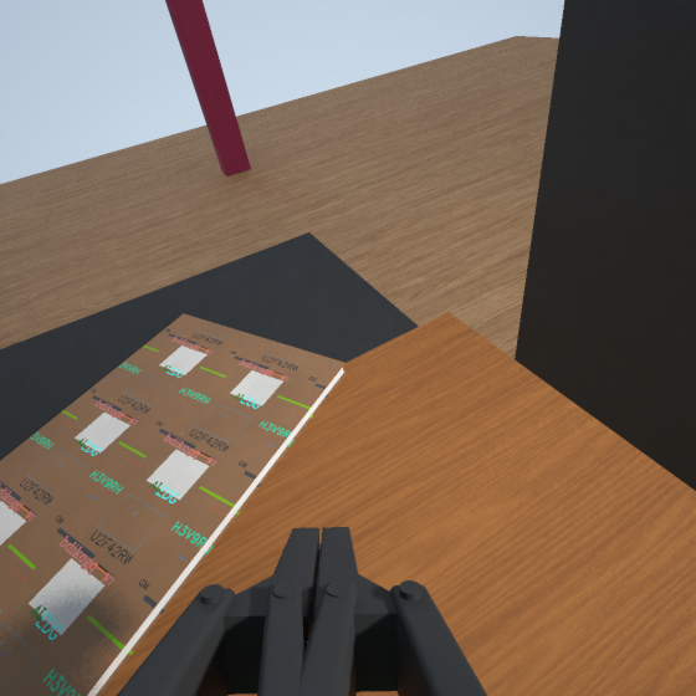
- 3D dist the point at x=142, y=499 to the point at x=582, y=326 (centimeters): 64.8
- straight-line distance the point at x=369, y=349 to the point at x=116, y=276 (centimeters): 211.4
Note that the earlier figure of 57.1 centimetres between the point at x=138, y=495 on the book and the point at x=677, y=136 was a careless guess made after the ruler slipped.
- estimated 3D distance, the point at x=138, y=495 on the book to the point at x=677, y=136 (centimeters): 58.5
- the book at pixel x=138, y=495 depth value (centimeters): 25.3
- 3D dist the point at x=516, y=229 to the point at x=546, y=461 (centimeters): 183.5
